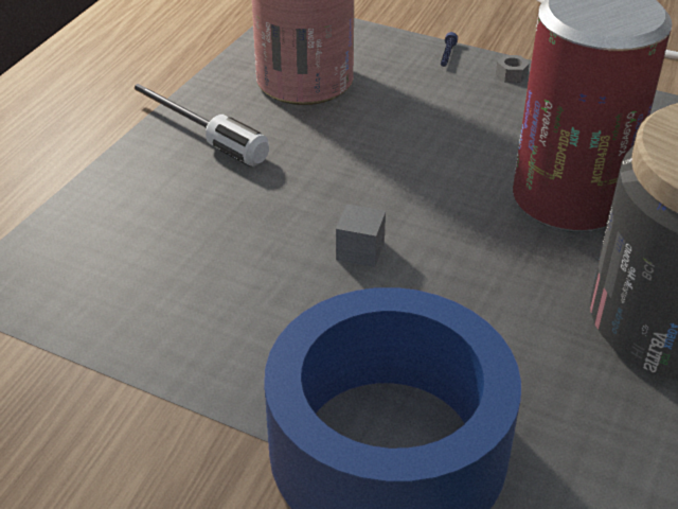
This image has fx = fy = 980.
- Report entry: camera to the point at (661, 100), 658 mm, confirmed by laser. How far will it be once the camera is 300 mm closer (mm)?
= 358
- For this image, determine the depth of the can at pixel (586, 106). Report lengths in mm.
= 496
